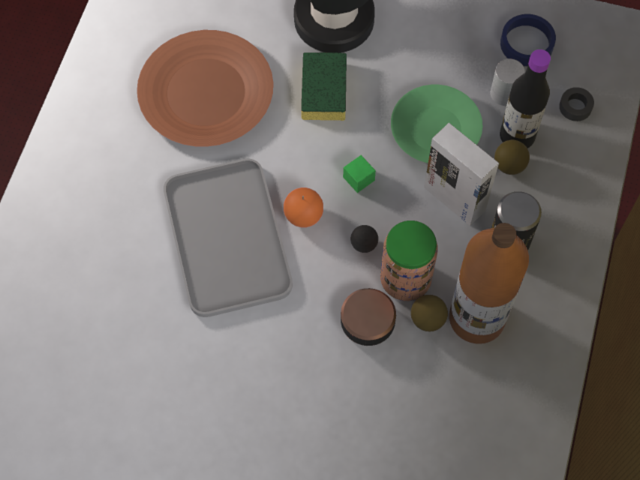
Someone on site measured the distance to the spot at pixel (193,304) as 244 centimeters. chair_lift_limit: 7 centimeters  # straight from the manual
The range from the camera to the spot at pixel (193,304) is 244 centimeters.
